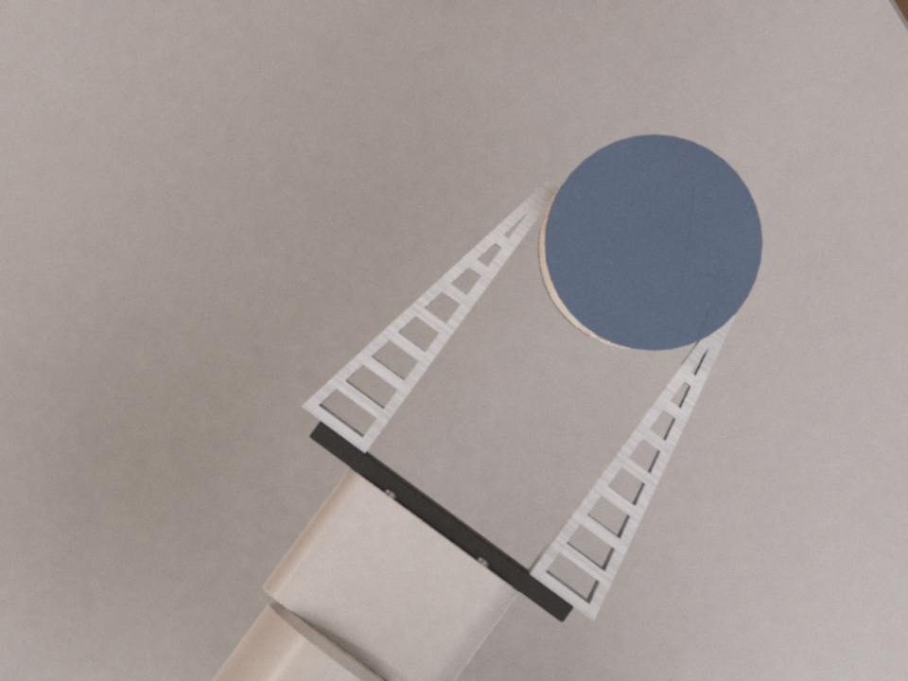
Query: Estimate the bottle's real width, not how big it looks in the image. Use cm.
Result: Something like 6.2 centimetres.
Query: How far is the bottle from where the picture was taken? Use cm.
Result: 111.9 centimetres, roughly.
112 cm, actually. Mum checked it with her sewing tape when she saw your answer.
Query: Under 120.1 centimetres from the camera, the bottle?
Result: yes
